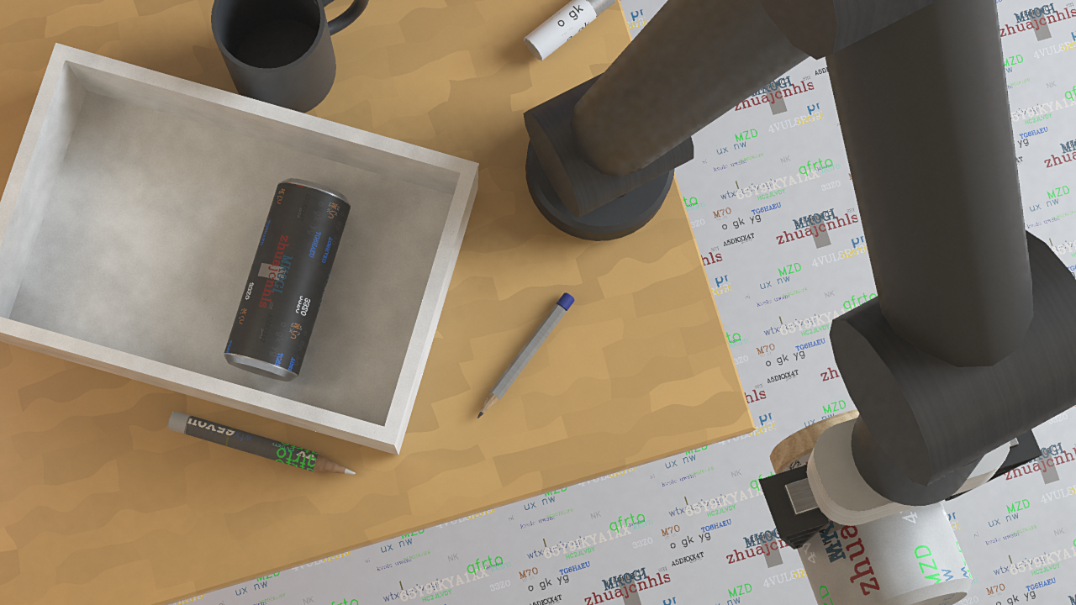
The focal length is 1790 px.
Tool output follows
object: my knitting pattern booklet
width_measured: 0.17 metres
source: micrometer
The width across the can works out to 0.05 metres.
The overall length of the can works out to 0.14 metres.
